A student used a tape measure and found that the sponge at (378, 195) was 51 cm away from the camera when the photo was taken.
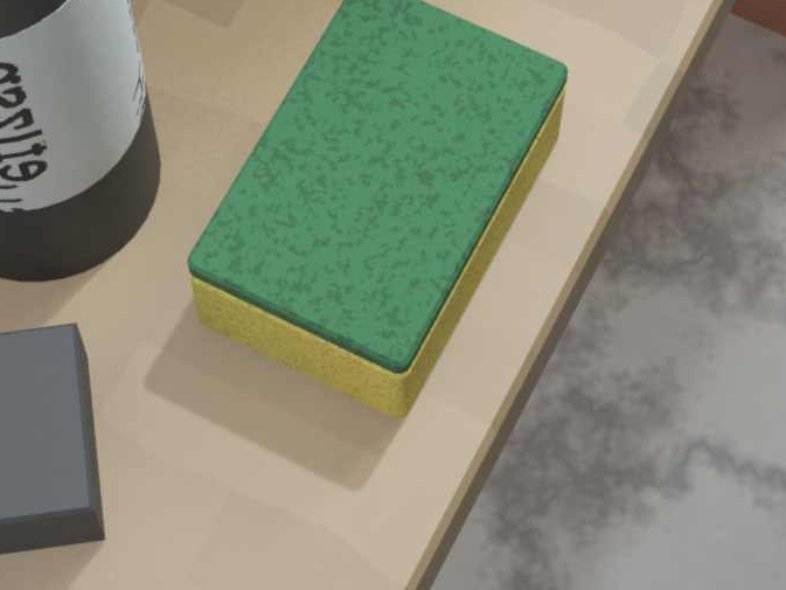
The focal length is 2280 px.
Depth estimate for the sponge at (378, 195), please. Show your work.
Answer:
Distance ≈ 51.0 cm (your figure)
Answer: 51.0 cm
